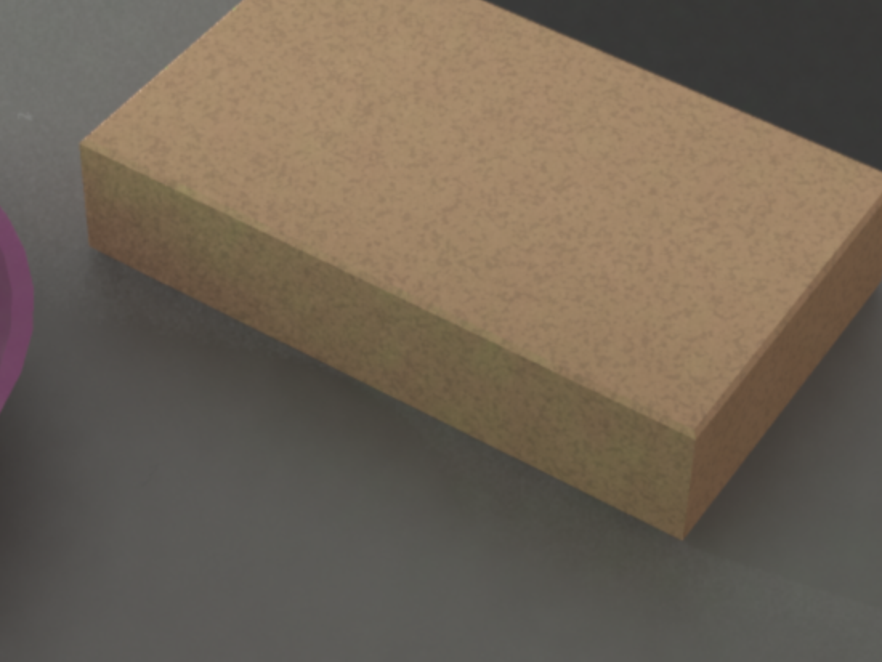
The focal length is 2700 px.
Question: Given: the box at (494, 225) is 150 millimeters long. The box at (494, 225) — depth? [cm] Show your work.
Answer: Physical size = 15.0 cm, as given
Edges: (176, 57), (812, 371)
Apparent size = √((812 - 176)² + (371 - 57)²) = 709 px
Depth = focal length · physical size / apparent size = 2700 · 15.0 / 709 = 57.1 cm
